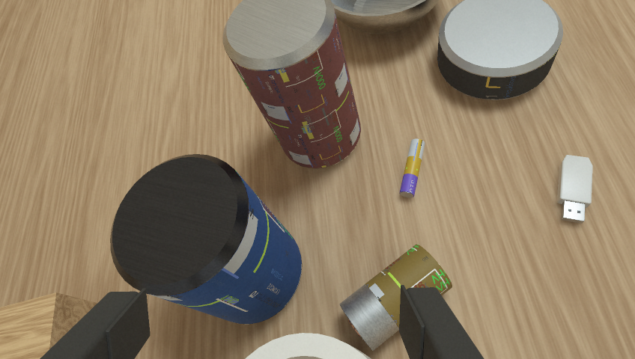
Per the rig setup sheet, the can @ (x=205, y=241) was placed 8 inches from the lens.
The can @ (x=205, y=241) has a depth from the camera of 8 inches.
